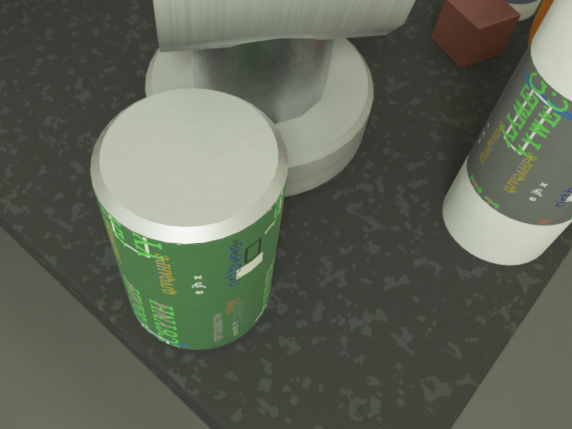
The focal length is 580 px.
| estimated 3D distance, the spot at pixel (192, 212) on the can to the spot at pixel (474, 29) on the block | 11 in |
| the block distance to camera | 15 in |
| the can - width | 3 in |
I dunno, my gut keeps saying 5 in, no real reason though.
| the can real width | 3 in |
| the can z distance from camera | 8 in |
